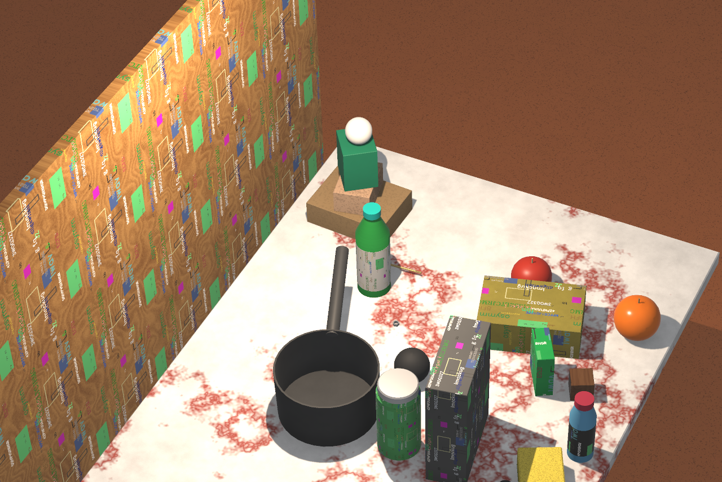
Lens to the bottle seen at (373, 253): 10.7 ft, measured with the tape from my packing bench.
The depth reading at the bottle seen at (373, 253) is 10.7 ft.
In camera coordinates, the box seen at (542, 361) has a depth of 10.2 ft.
